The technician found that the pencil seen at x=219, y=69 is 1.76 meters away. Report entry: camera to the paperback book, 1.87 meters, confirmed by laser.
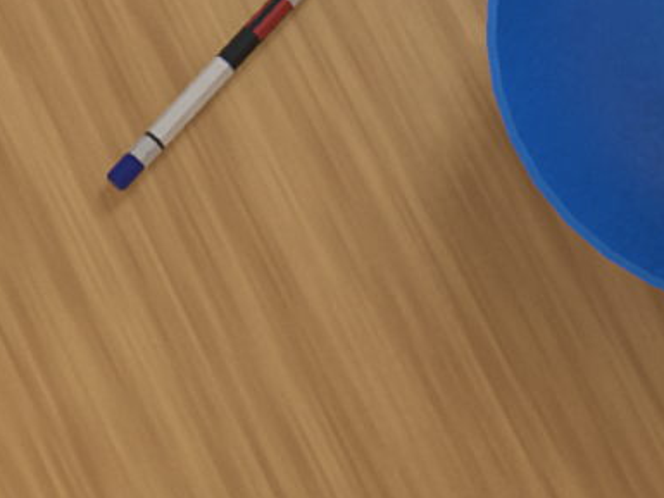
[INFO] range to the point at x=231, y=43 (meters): 1.76
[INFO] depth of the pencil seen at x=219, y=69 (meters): 1.76
